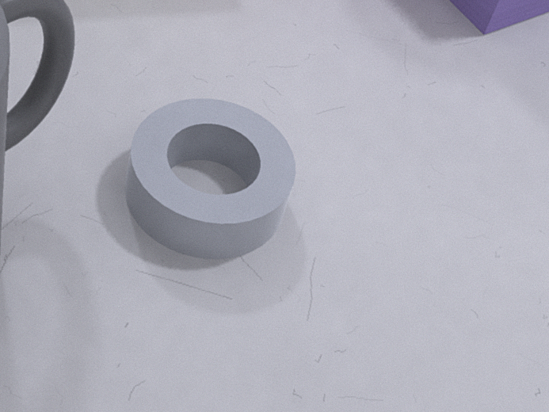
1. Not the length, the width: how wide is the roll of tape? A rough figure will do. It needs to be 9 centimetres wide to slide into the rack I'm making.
5 centimetres
